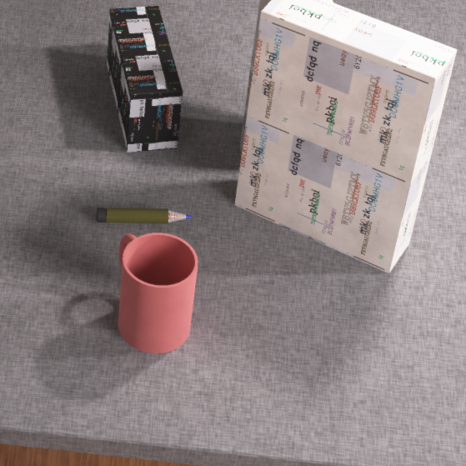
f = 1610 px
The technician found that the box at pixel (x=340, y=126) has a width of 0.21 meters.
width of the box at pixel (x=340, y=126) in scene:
0.21 meters
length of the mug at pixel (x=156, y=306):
0.13 meters
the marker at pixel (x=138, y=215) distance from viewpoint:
1.92 meters
